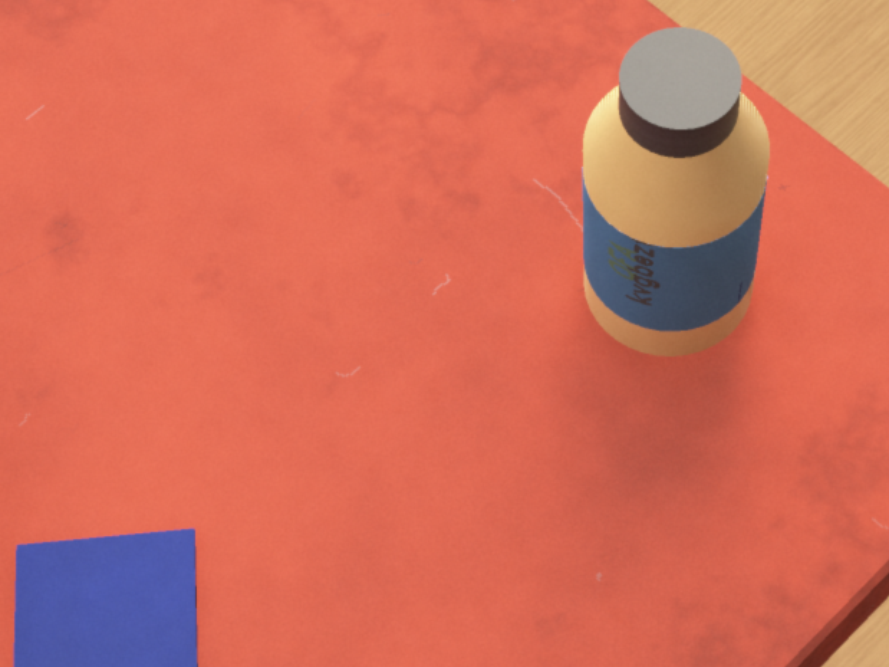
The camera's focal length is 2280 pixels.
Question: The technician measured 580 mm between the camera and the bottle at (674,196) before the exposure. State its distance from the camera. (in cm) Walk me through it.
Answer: Distance from the camera = 58.0 cm (your figure)
So the depth is 58.0 cm.
